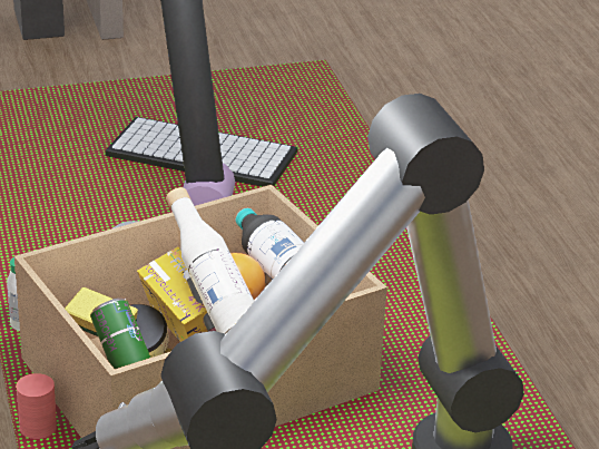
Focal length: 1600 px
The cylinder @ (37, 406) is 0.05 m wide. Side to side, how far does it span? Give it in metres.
0.05 m.
